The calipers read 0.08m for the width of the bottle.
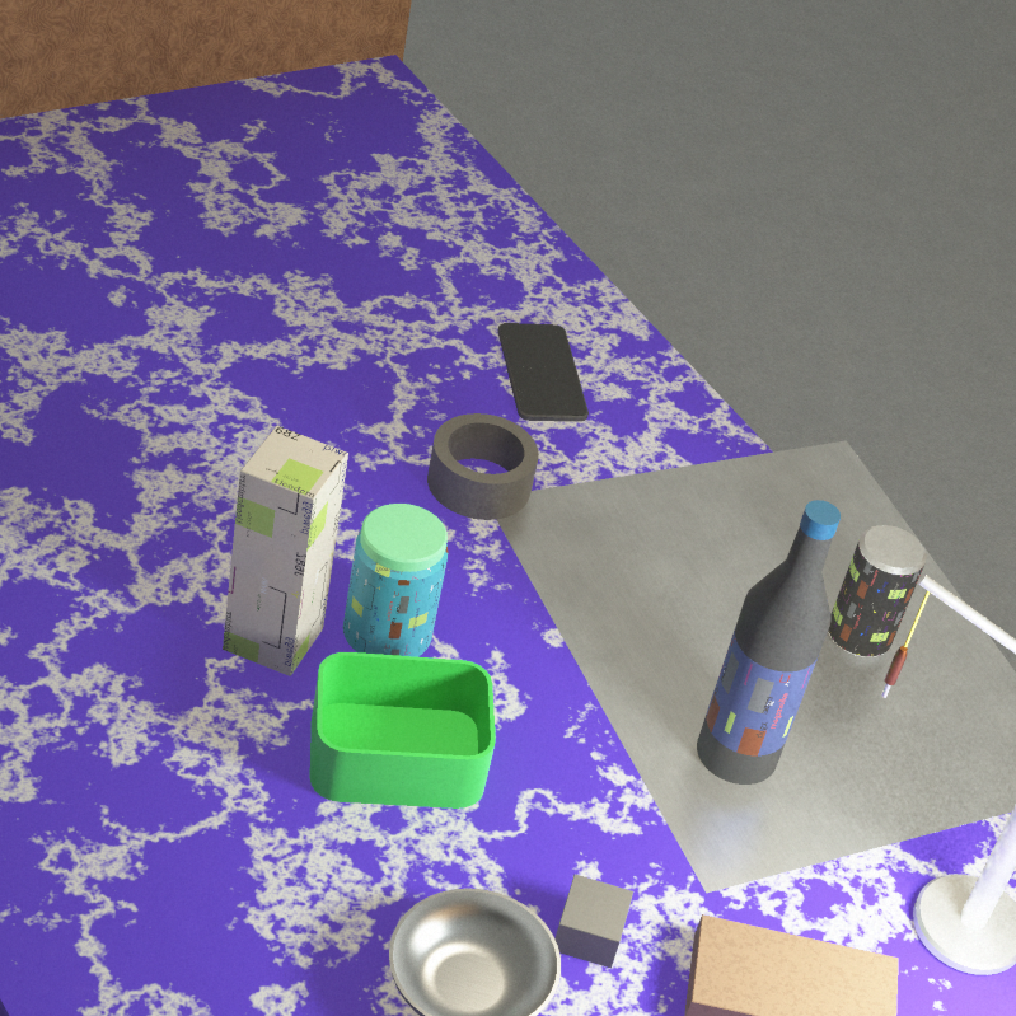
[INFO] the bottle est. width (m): 0.08
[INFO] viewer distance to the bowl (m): 1.8
